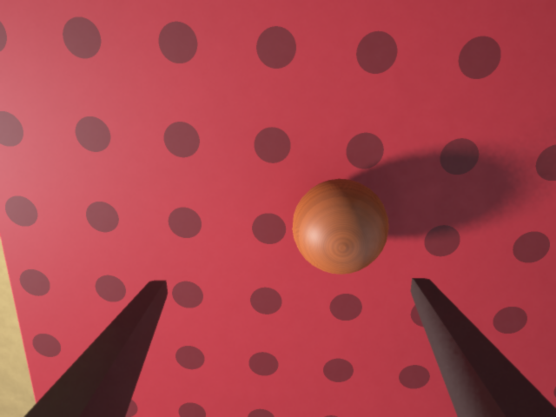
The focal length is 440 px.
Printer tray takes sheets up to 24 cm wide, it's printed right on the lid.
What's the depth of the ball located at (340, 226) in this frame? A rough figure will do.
17 cm.
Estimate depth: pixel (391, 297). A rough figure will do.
22 cm.
